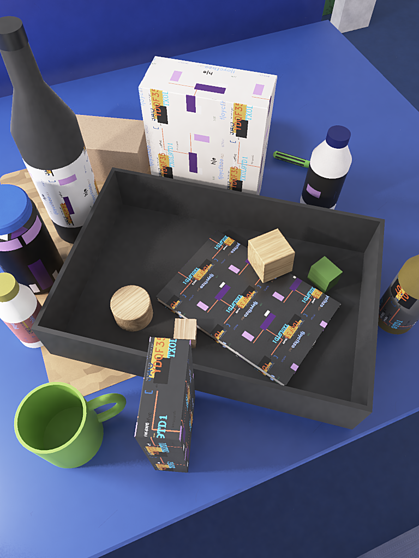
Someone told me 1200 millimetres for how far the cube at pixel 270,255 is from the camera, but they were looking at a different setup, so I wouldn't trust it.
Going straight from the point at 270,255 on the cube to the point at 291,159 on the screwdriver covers 241 millimetres.
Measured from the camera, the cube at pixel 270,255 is 579 millimetres away.
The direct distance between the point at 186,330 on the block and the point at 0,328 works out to 249 millimetres.
